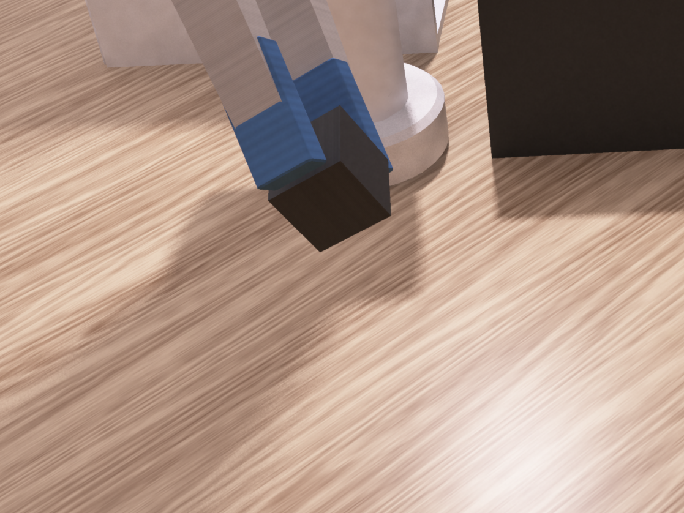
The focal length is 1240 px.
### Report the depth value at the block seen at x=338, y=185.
12.2 in

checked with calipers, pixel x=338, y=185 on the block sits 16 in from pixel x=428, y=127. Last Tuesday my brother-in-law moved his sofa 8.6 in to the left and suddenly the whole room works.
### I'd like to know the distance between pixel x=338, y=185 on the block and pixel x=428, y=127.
16 in

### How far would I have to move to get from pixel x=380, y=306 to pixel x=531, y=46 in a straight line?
6.5 in

